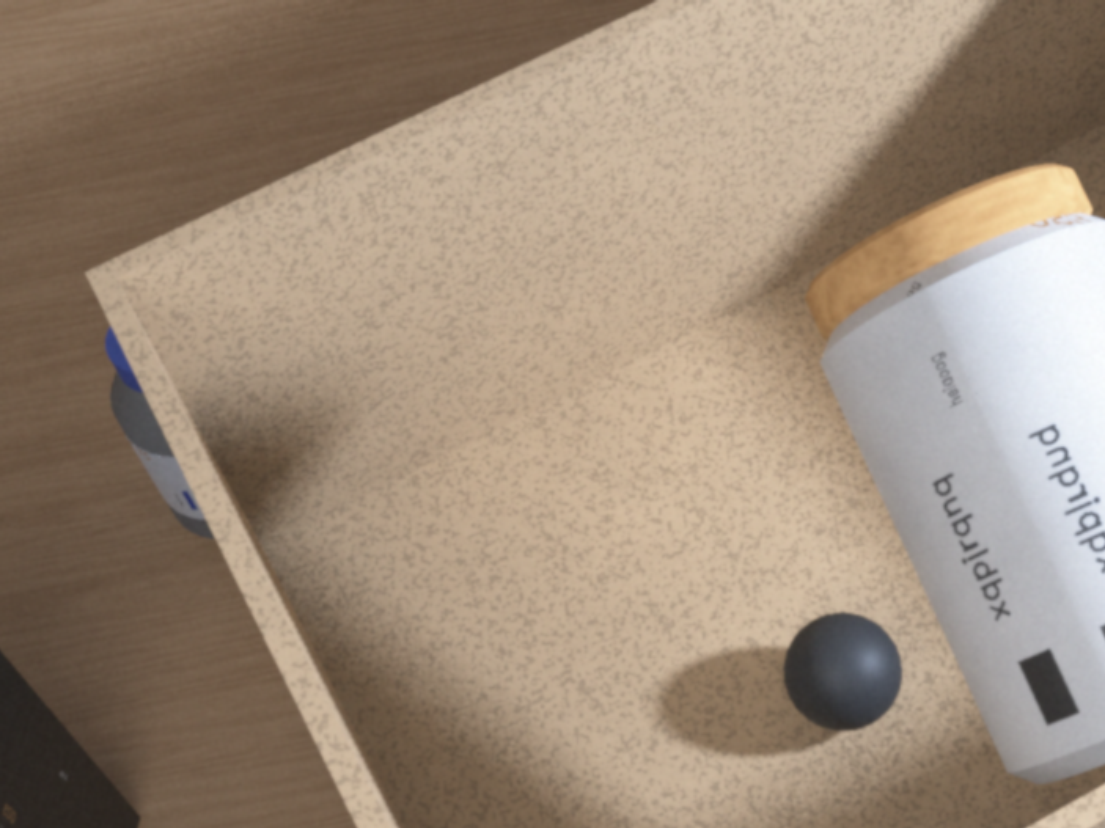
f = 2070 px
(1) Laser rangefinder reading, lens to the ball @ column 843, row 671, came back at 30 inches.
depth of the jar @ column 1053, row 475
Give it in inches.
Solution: 22.9 inches
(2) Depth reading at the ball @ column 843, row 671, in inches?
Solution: 30 inches
